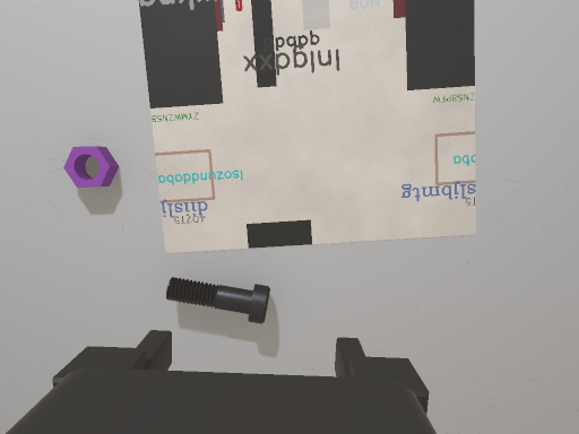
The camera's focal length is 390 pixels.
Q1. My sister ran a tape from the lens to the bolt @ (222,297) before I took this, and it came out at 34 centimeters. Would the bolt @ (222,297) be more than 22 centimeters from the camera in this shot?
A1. Yes.

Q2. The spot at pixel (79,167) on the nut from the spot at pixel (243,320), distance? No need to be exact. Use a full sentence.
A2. A straight line from the spot at pixel (79,167) on the nut to the spot at pixel (243,320) would be 20 centimeters long.

